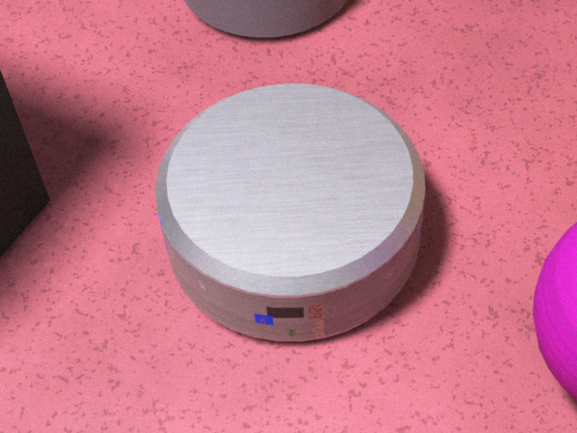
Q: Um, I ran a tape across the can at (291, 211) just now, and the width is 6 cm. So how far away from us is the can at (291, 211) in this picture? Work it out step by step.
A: Real size ≈ 6.0 cm, as given
Edge pixels: (158, 212), (423, 212)
Size in the image = 423 - 158 = 265 px
Focal length ≈ 1050 px
Distance = focal length * real size / size in the image = 1050 * 6.0 / 265 = 23.8 cm
